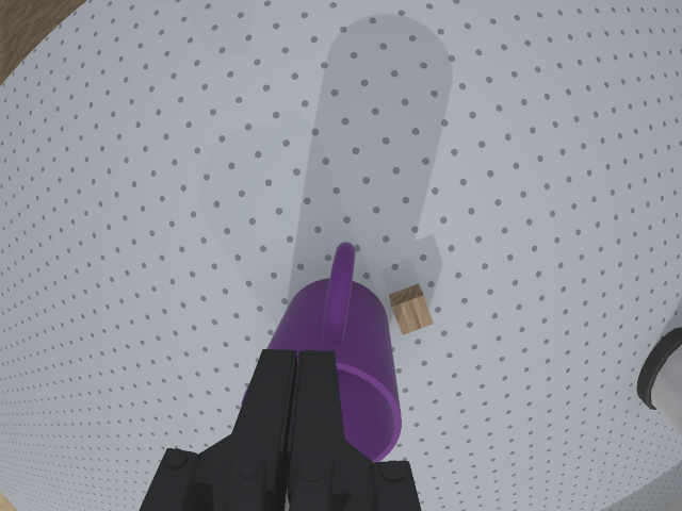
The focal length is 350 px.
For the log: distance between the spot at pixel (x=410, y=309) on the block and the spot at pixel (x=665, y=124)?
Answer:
0.267 m
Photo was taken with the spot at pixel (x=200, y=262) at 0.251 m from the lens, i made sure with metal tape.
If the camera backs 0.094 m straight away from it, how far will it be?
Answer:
0.345 m
